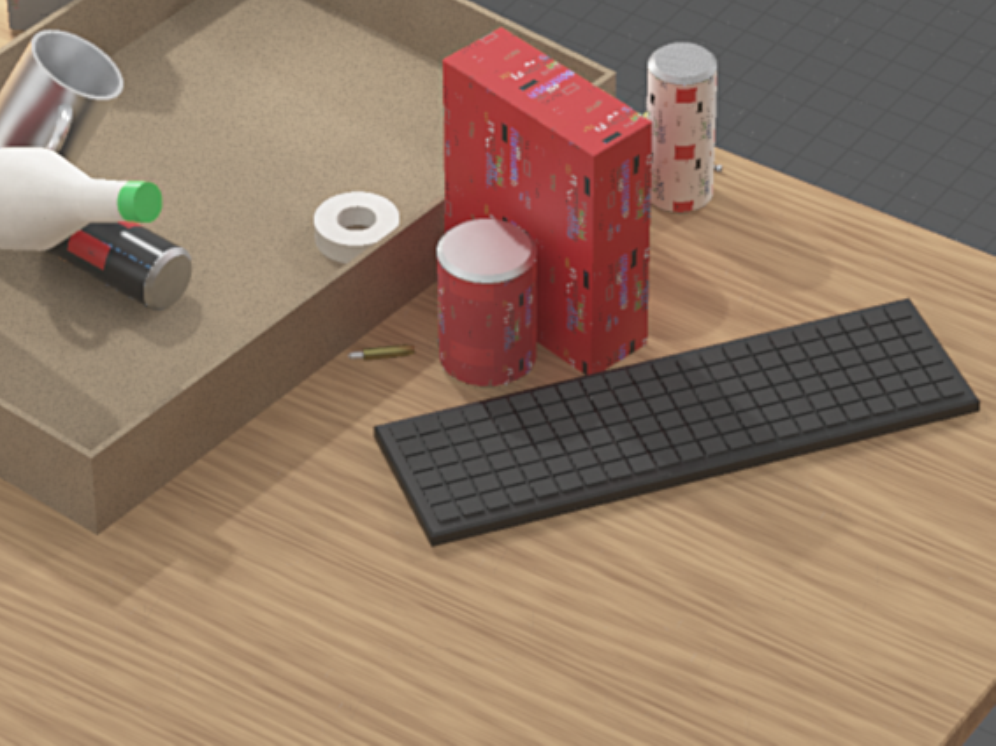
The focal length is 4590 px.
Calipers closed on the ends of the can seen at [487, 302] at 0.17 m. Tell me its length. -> Based on your figure, 0.17 m.
